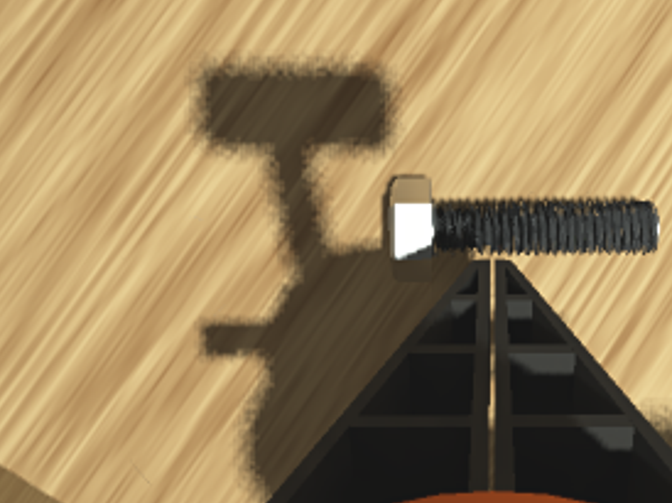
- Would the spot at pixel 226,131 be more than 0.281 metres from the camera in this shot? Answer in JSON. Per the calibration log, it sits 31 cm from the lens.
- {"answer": true}
